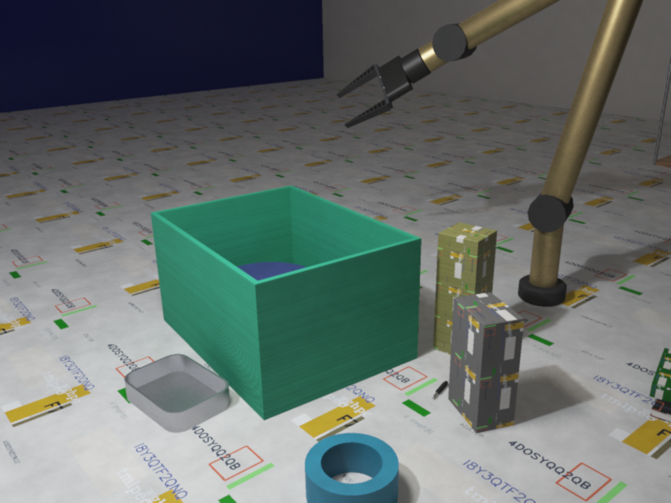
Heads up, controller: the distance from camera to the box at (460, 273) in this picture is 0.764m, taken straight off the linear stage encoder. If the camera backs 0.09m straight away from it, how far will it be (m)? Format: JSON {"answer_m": 0.854}
